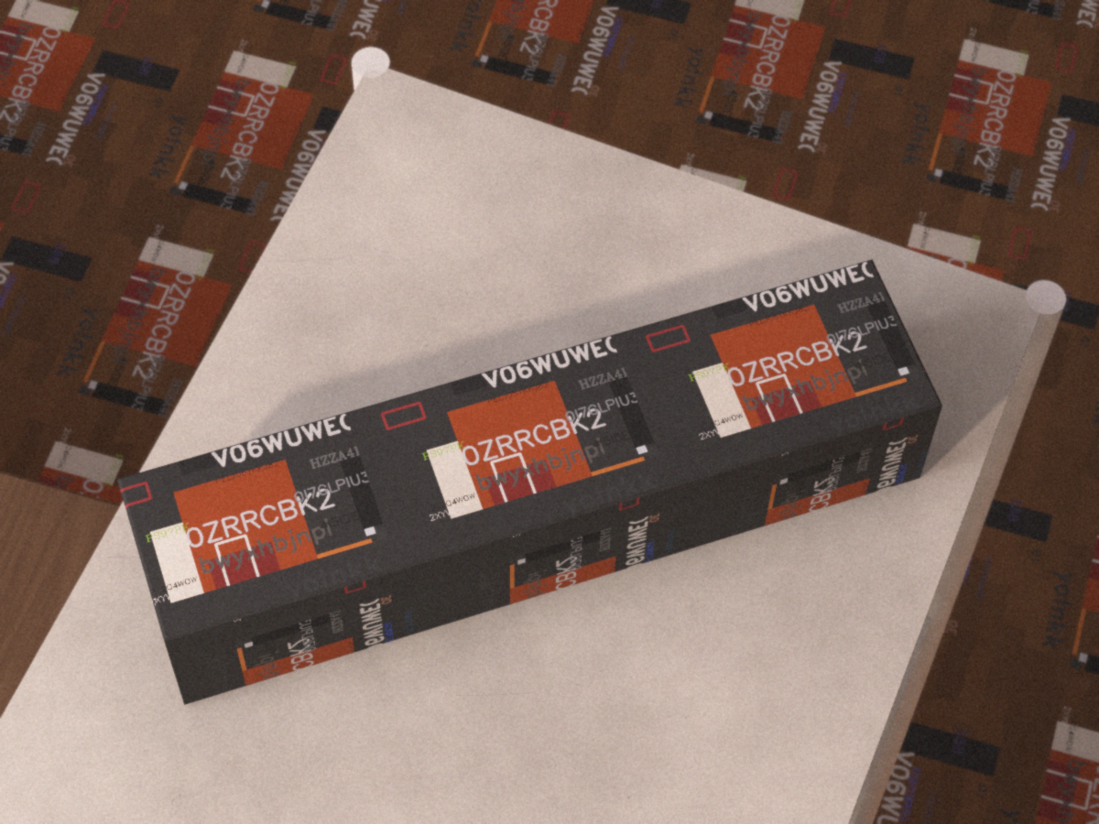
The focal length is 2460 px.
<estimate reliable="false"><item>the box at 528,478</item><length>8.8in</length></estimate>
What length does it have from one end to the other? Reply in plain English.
That's around 7.7in.
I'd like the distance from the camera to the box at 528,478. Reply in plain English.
Around 23.2in.
